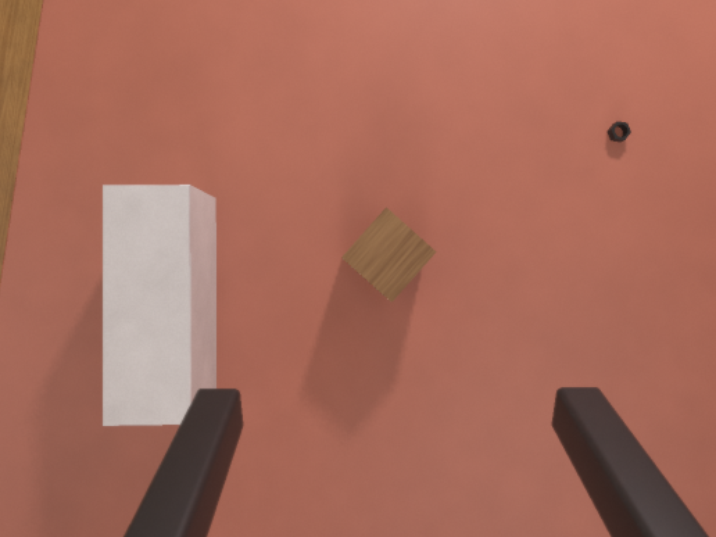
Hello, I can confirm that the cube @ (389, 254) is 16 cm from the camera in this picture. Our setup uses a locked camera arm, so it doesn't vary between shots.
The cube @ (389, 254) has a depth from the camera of 16 cm.
